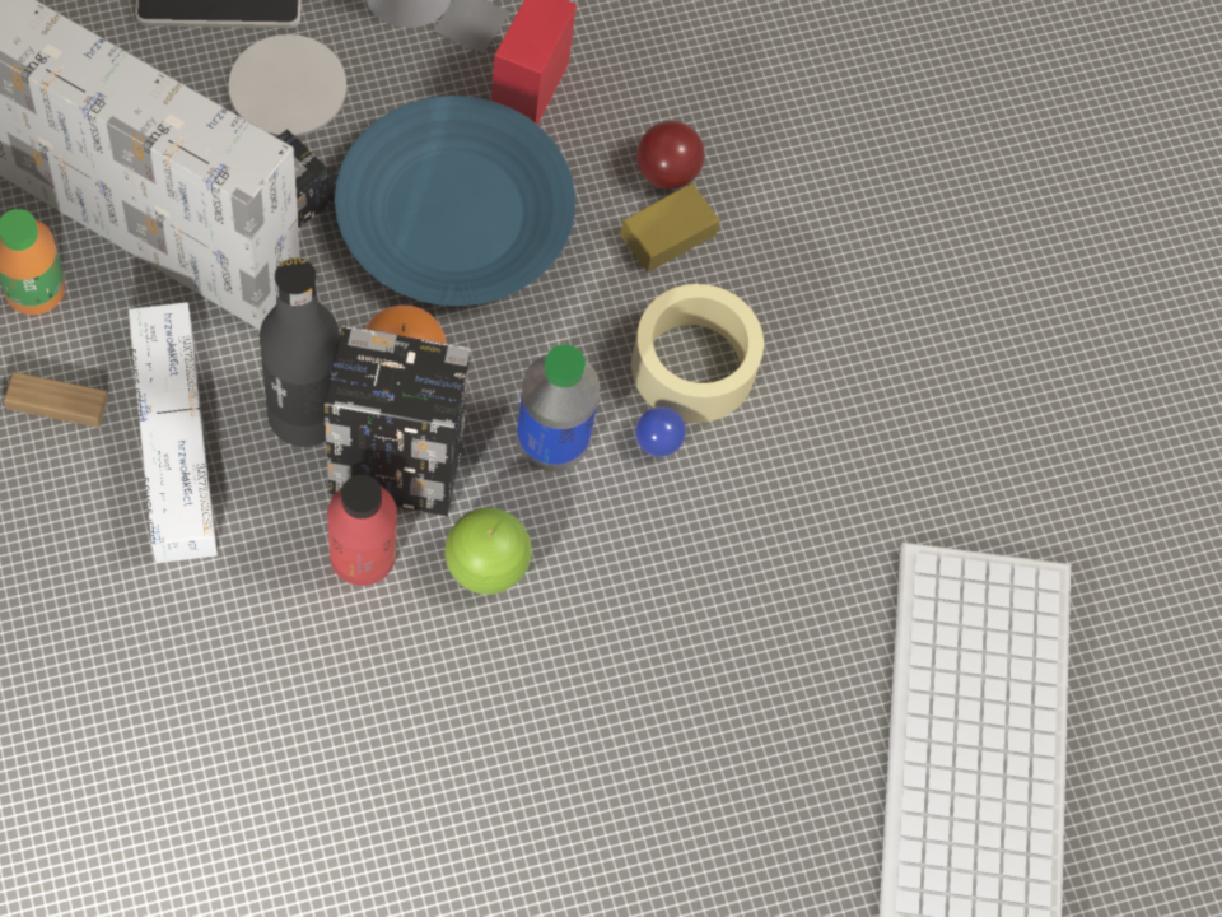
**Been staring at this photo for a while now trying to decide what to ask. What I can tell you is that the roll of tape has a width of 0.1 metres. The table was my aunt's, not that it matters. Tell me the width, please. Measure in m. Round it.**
It's 0.1 metres, as stated.

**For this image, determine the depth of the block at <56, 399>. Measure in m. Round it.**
The camera is 1.9 metres from the block at <56, 399>.

